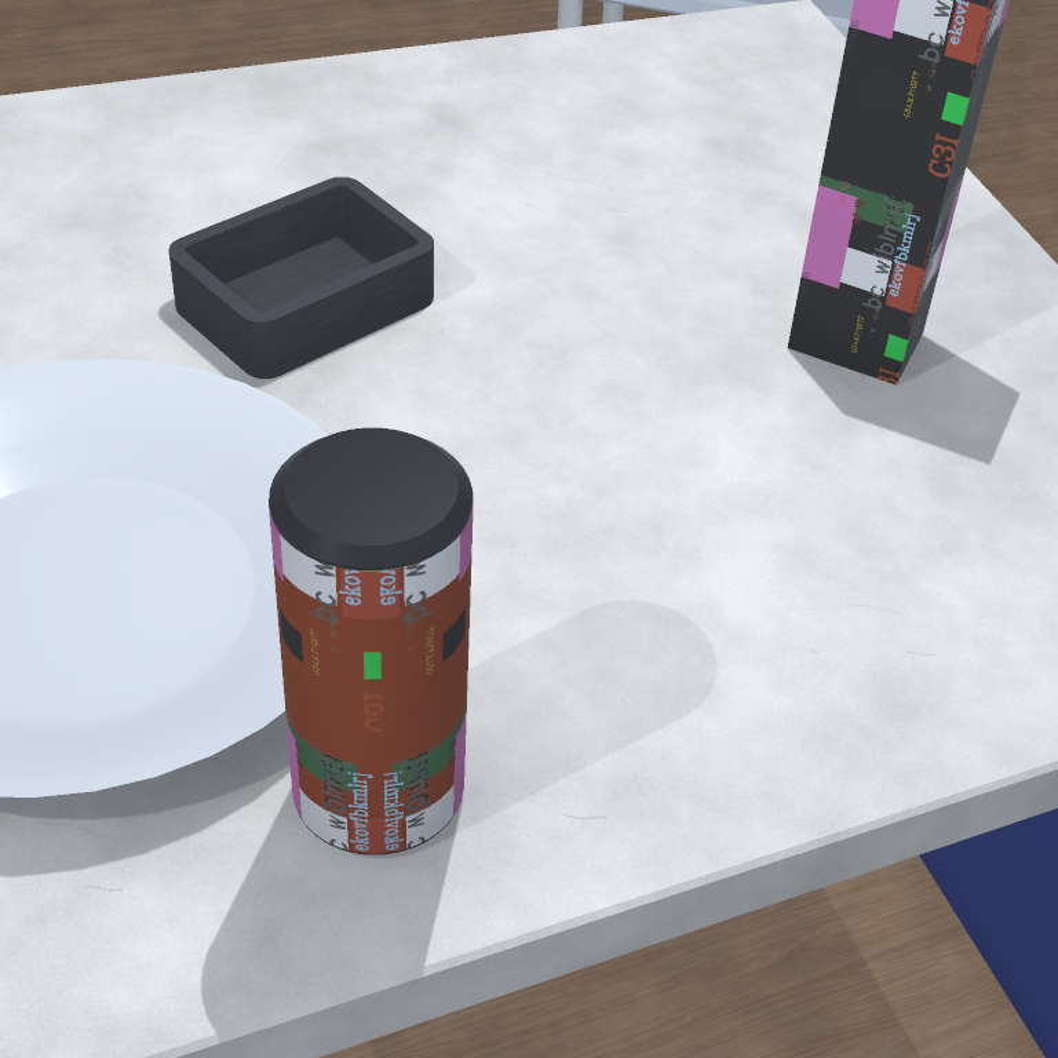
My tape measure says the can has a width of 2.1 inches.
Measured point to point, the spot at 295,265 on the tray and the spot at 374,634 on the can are 13.1 inches apart.
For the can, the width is 2.1 inches.
